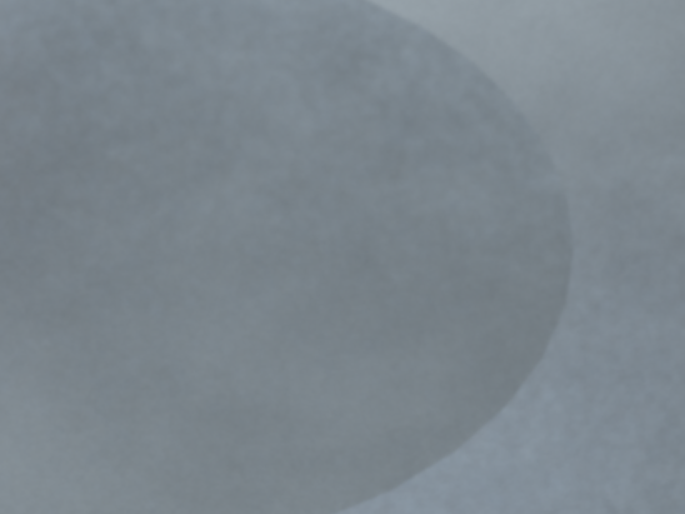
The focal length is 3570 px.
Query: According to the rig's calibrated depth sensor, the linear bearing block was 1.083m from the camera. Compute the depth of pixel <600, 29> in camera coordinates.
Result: It's roughly 0.537m from the lens.
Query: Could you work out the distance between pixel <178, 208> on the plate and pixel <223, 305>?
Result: I get 0.022m.
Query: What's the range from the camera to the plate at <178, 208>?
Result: I'd estimate 0.512m.
